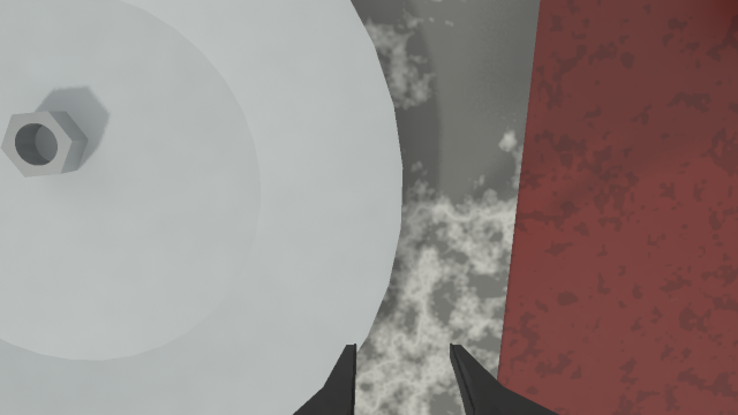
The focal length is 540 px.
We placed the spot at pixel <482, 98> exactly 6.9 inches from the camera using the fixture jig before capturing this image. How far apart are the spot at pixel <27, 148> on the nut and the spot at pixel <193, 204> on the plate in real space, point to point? 2.1 inches
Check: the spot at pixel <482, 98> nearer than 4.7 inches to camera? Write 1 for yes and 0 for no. 0
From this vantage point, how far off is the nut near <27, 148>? 6.6 inches
